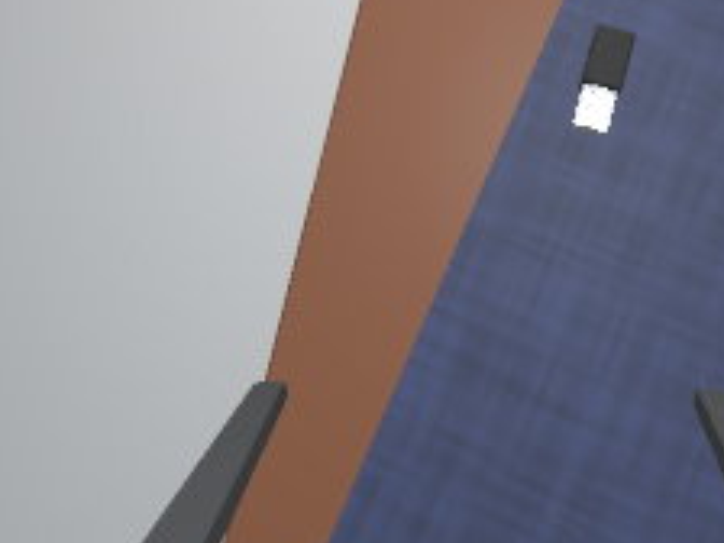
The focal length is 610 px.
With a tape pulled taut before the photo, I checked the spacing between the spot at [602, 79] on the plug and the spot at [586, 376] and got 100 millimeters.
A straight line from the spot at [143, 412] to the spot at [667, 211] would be 1184 millimeters long.
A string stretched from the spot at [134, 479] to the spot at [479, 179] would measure 1188 millimeters.
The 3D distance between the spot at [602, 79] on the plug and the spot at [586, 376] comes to 100 millimeters.
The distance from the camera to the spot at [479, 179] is 210 millimeters.
